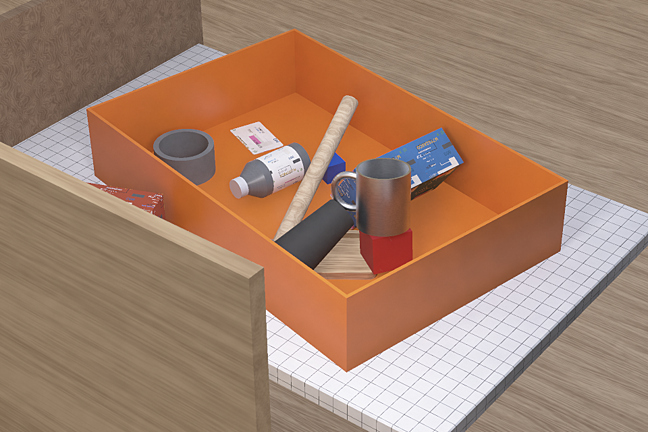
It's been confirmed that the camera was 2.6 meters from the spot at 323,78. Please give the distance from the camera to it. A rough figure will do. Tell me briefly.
The camera is 2.6 meters from the spot at 323,78.
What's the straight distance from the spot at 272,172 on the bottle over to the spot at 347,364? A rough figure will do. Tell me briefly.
I get 0.5 meters.
